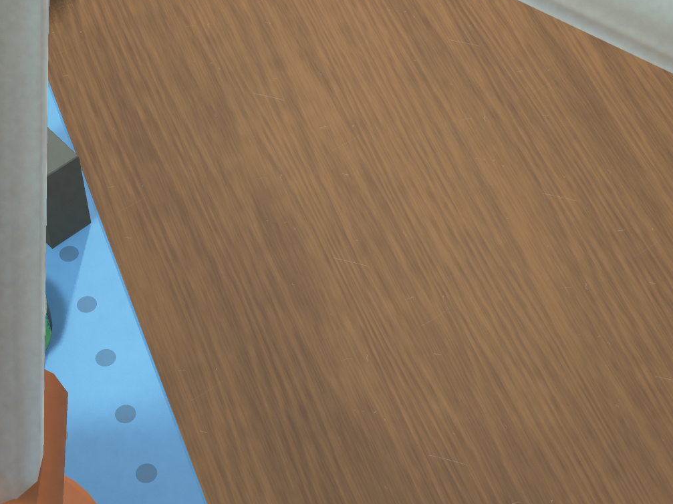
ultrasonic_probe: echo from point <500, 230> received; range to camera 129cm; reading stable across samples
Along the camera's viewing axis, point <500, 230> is 129cm out.
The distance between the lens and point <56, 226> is 71.2cm.
